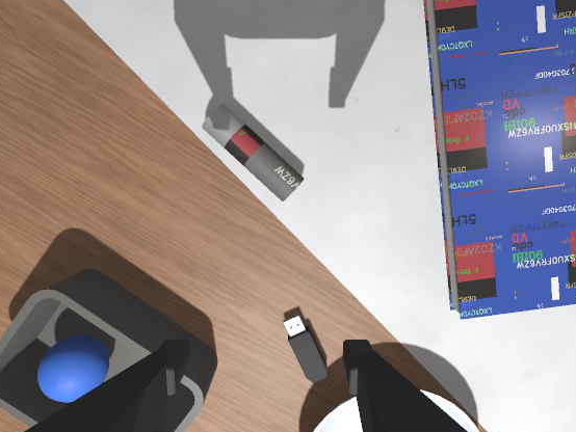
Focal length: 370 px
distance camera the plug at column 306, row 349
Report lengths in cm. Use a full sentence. The depth at the plug at column 306, row 349 is 25.8cm.
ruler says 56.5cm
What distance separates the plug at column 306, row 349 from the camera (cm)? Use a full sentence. In camera coordinates, the plug at column 306, row 349 has a depth of 56.5cm.
